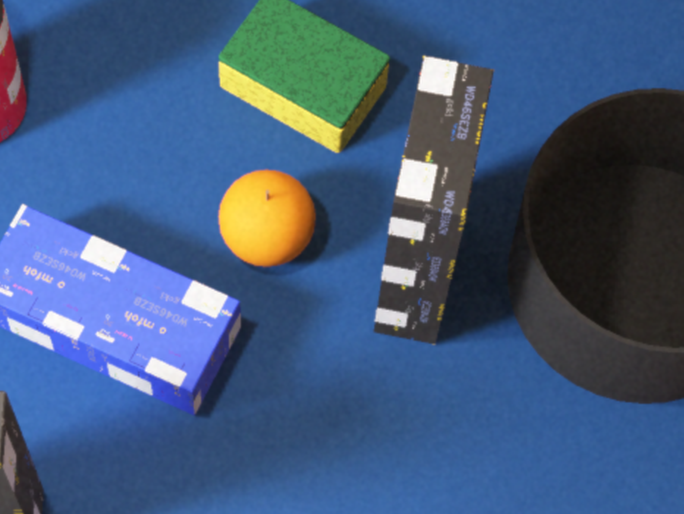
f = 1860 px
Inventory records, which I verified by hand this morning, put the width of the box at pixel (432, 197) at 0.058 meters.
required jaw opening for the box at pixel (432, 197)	0.058 meters
